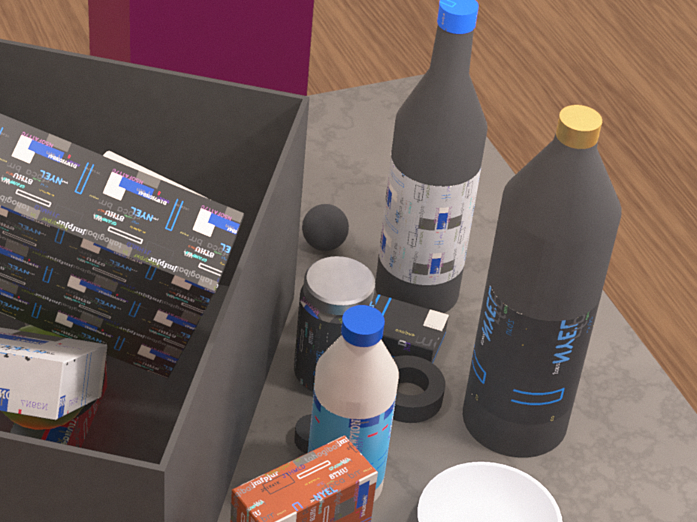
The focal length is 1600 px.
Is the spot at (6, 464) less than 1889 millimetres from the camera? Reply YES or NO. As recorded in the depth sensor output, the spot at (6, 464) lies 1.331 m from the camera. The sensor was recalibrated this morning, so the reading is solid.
YES.
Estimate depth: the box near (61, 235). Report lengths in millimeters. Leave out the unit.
1372
